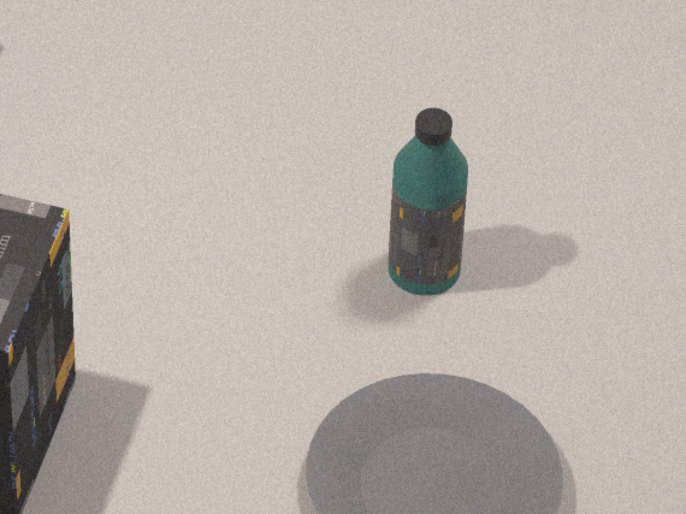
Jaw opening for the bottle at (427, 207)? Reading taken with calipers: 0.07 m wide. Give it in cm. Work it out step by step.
Actual size ≈ 7.0 cm (from the question)
There's nothing to calculate: the width is 7.0 cm.
